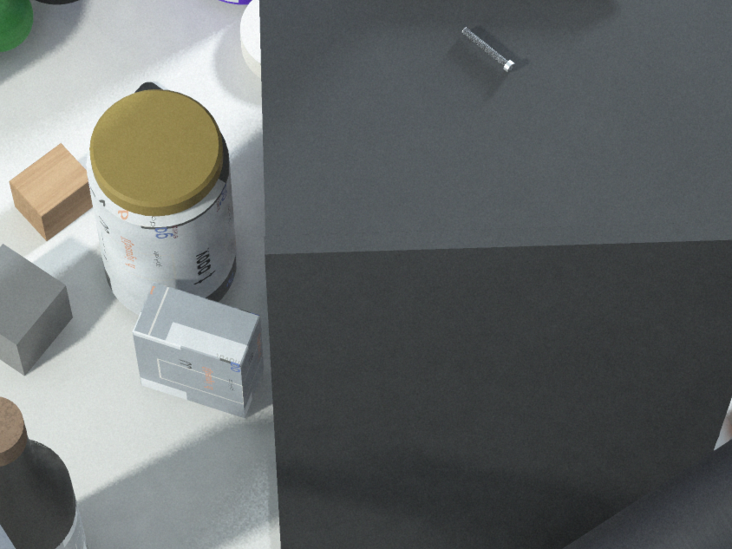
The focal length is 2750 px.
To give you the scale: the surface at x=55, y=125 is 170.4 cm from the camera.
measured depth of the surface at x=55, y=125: 170.4 cm
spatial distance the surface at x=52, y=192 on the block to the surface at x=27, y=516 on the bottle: 28.2 cm
